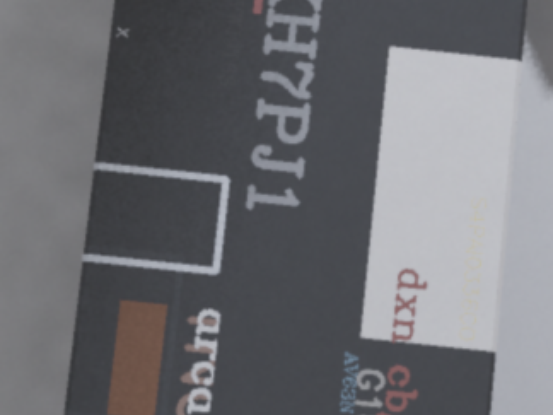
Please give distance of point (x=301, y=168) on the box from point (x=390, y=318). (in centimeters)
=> 2.7 cm
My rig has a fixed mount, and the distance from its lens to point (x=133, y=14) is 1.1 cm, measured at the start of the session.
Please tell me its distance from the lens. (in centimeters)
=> About 50.6 cm, going by the photo. Is 1.1 cm a typo?
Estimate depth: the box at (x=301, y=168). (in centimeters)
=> 50.2 cm
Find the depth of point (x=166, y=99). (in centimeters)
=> 50.4 cm
